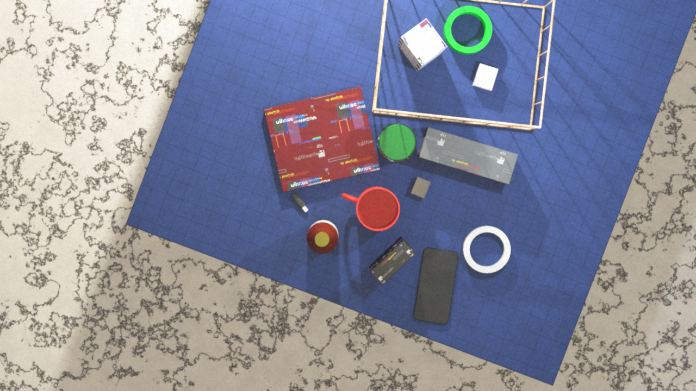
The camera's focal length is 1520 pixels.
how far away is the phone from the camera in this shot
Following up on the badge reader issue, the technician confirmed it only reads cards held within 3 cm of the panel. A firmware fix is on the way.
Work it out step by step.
Physical size ≈ 16.1 cm
Opposite edges: (430, 322), (441, 249)
Size in pixels = √((441 − 430)² + (322 − 249)²) = 74 px
Distance from the camera = focal length × physical size ÷ size in pixels = 1520 × 16.1 ÷ 74 = 330.7 cm
